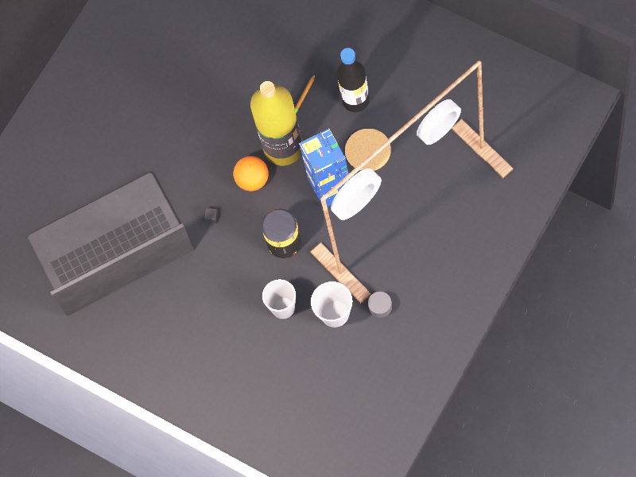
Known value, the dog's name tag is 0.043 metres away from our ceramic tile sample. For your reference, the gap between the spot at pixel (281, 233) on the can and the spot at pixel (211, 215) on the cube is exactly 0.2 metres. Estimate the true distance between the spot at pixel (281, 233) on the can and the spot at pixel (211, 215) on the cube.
0.2 metres
